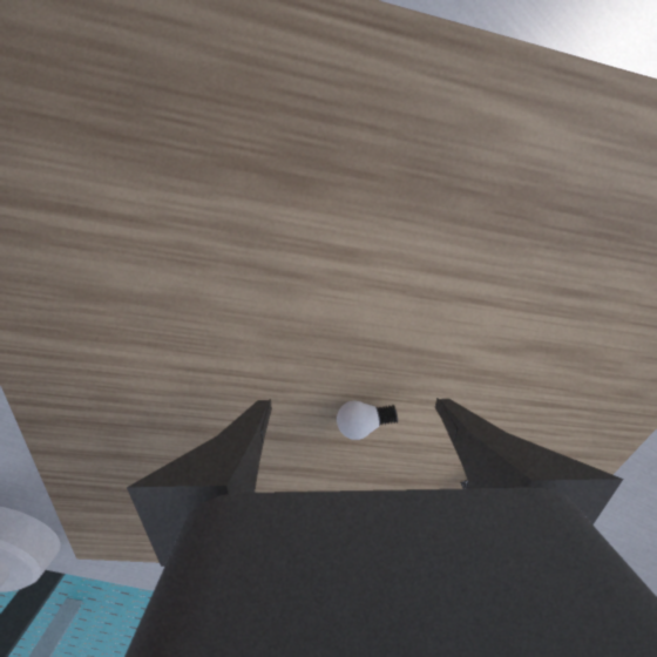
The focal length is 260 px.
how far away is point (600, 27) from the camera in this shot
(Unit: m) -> 0.1 metres.
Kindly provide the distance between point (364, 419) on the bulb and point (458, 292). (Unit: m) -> 0.09 metres.
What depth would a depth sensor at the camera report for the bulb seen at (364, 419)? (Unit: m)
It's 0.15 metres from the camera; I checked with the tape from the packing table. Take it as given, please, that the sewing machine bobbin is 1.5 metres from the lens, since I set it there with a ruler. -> 0.15 metres.
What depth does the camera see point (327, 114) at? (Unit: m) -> 0.105 metres.
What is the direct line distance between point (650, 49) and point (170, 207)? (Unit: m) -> 0.205 metres.
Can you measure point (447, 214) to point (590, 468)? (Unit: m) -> 0.108 metres.
